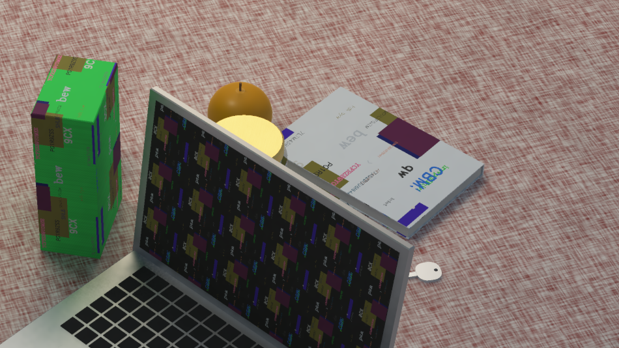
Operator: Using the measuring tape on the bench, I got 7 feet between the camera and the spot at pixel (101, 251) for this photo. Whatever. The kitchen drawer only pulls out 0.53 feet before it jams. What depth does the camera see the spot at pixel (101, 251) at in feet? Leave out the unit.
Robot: 7
